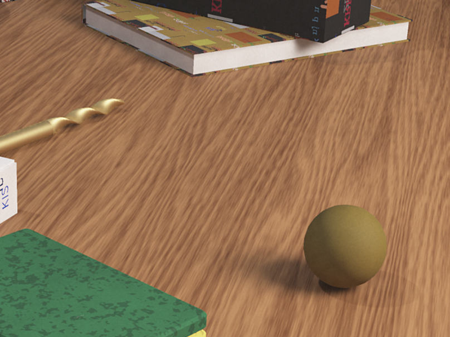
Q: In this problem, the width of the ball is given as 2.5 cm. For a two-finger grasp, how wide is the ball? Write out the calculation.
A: Physical span ≈ 2.5 cm (from the question)
So the width is 2.5 cm.
